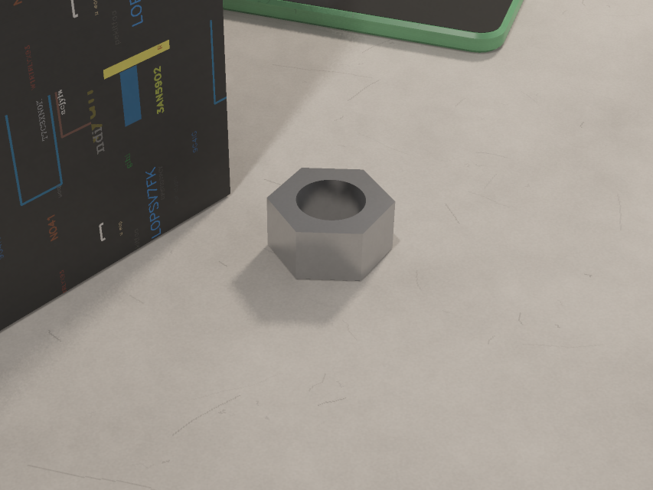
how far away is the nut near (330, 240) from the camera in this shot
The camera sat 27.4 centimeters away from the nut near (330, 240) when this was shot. 27.4 centimeters
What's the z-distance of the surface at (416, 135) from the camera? 33.3 centimeters
